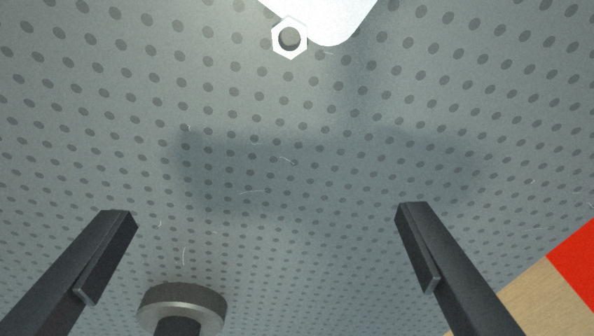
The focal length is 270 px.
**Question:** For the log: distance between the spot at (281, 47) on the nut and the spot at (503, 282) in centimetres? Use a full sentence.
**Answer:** Going straight from the spot at (281, 47) on the nut to the spot at (503, 282) covers 32.7 cm.

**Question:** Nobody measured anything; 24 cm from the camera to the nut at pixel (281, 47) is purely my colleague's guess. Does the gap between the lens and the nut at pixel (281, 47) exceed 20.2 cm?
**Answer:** Nope

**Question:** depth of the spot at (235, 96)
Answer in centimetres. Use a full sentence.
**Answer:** In camera coordinates, the spot at (235, 96) has a depth of 15.6 cm.

